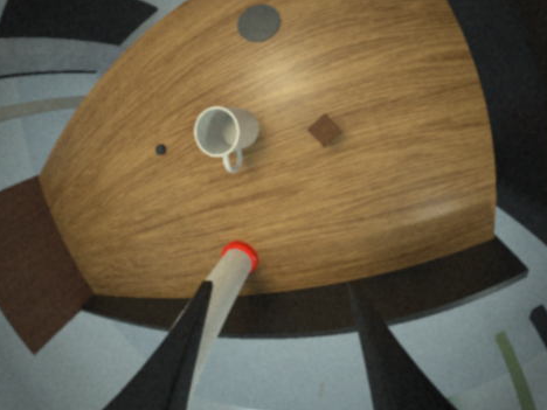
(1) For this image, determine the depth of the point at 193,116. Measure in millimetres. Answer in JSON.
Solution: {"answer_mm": 438}
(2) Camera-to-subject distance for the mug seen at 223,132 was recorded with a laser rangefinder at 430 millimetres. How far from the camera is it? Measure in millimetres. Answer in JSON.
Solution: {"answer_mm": 430}
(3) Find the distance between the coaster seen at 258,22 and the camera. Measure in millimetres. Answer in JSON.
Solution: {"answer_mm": 331}
